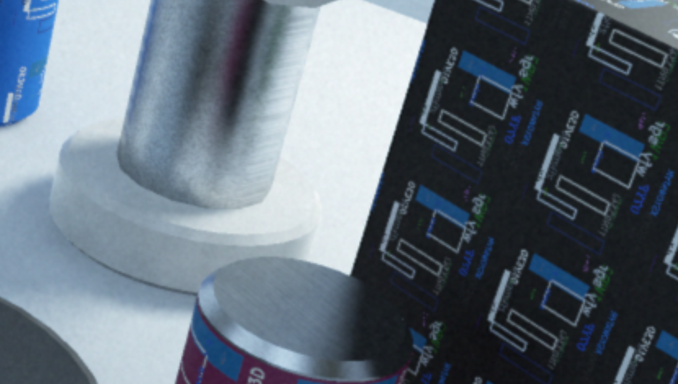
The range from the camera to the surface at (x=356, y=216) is 857 mm.
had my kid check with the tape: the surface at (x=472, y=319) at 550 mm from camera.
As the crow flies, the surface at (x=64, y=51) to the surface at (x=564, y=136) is 525 mm.
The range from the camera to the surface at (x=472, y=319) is 550 mm.
